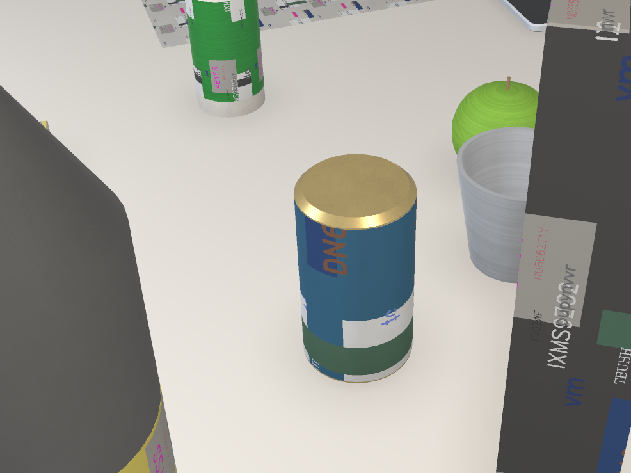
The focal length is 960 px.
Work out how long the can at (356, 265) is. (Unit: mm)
132

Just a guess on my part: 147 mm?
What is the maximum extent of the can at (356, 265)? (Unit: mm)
132

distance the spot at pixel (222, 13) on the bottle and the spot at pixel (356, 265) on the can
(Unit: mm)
318

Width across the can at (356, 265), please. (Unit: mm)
63

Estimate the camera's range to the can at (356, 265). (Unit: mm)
504

